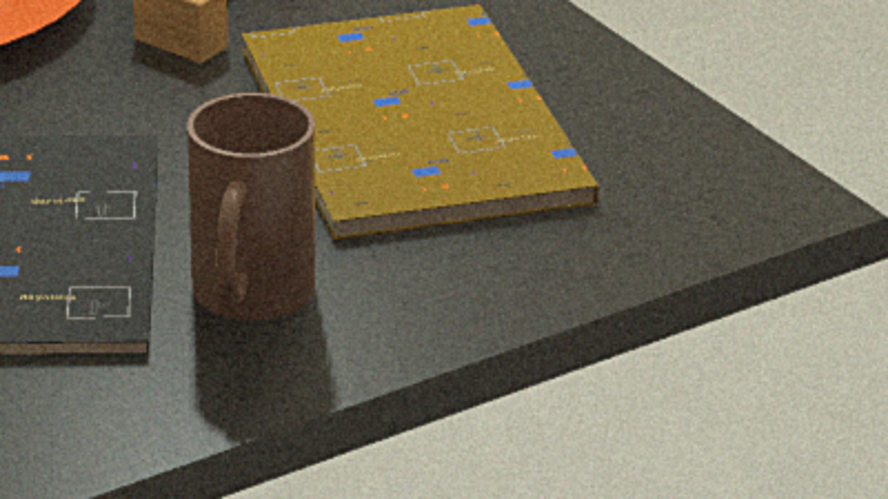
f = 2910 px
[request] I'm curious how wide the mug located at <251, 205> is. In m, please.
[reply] 0.07 m
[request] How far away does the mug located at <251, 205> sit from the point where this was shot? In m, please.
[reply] 1.56 m
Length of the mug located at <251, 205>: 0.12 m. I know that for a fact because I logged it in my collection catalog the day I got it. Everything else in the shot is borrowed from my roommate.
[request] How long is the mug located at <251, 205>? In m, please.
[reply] 0.12 m
